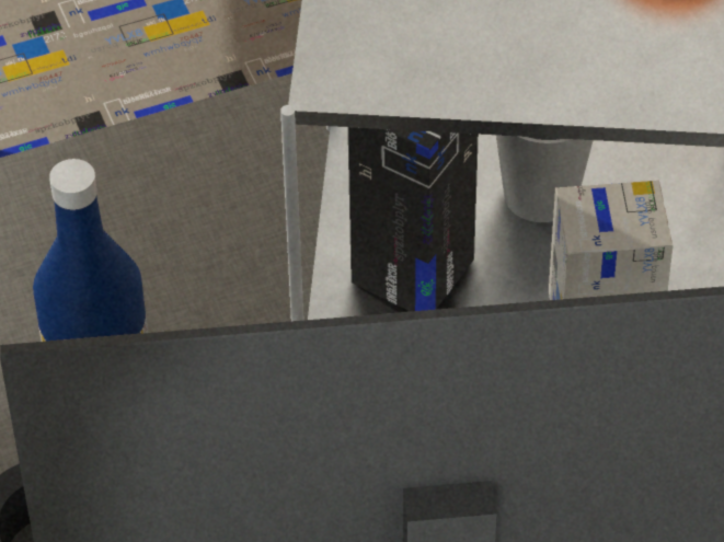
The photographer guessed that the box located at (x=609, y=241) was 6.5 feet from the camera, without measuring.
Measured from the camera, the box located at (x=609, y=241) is 6.7 feet away.
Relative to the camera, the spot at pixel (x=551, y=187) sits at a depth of 7.1 feet.
